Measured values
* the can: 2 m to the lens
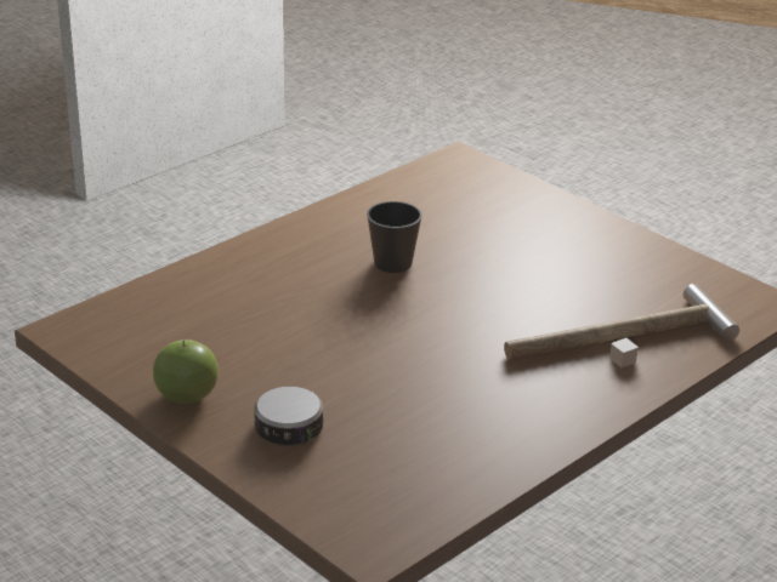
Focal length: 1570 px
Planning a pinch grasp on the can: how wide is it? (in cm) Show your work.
Depth ≈ 200.0 cm (given)
Edge pixels: (254, 416), (322, 416)
Size in the image = 322 - 254 = 68 px
True size = depth · size in the image / focal length = 200.0 · 68 / 1570 = 8.7 cm
